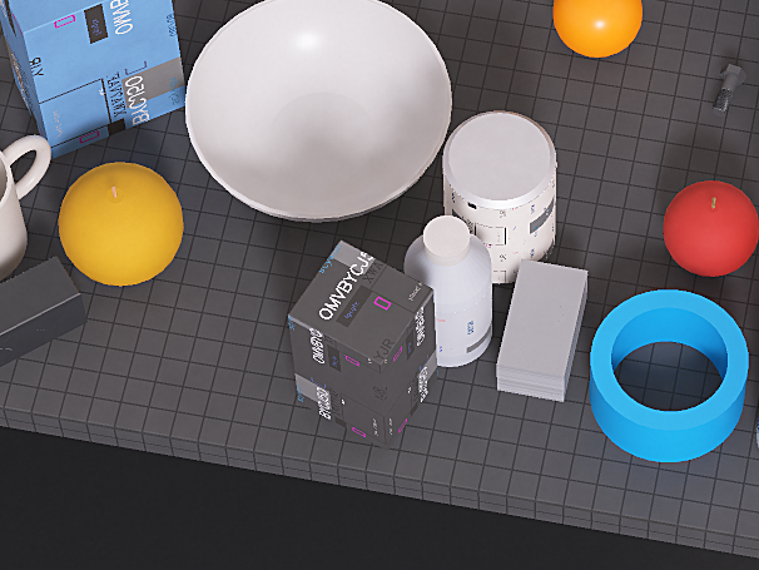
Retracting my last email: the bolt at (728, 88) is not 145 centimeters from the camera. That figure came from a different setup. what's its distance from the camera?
244 centimeters.

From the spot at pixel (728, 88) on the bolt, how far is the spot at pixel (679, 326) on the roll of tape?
19 centimeters.

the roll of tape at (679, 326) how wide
10 centimeters.

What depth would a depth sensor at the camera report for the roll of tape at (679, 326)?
234 centimeters.

